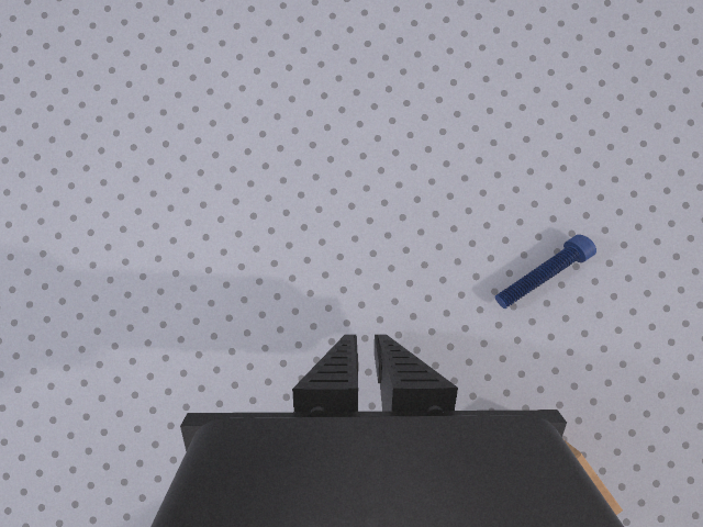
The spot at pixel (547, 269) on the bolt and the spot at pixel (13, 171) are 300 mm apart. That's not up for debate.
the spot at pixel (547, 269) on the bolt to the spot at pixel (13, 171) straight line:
300 mm
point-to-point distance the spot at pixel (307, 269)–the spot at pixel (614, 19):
225 mm
